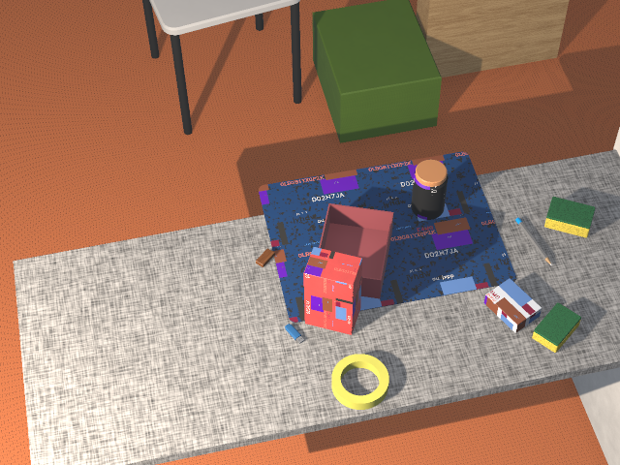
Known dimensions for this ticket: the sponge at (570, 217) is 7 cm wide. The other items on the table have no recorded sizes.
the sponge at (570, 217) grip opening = 7 cm
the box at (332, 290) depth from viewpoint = 174 cm
